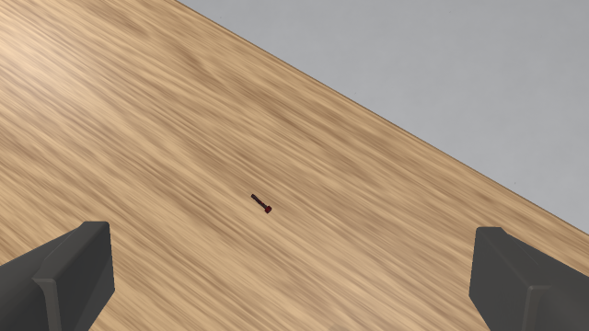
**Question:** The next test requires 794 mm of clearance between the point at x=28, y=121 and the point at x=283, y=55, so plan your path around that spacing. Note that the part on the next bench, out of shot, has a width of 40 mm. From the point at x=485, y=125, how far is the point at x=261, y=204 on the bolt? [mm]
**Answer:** About 850 mm apart.

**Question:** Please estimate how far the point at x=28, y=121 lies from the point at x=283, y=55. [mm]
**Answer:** Just about 837 mm.

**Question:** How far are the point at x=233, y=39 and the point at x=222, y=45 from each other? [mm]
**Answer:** Just about 10 mm.

